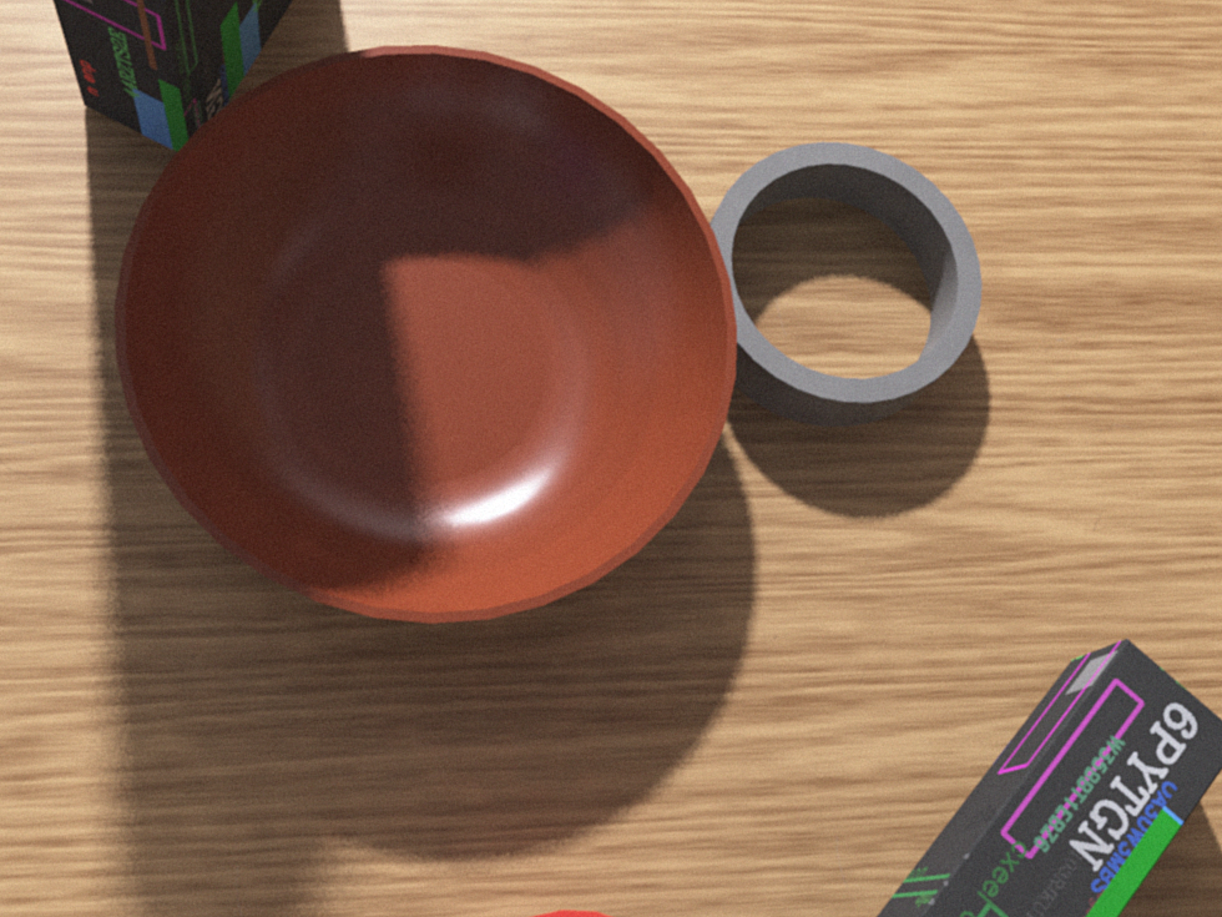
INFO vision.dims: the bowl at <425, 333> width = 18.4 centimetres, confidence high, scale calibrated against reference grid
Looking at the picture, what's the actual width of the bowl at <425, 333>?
18.4 centimetres
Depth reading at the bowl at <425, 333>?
49.3 centimetres
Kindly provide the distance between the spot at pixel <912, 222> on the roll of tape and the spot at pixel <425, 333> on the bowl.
17.1 centimetres
